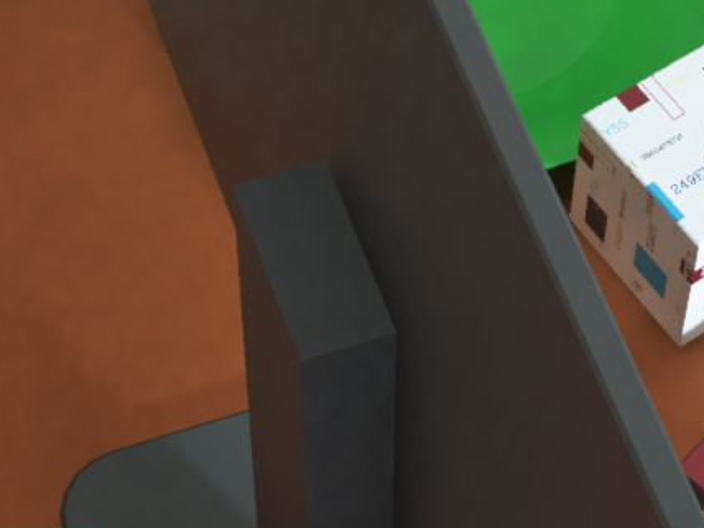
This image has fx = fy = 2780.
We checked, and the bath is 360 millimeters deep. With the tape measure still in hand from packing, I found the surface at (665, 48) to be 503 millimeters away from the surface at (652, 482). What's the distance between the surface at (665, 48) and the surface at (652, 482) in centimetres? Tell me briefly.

50.3 cm

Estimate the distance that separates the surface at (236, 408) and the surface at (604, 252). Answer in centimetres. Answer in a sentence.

It comes to 13 cm.

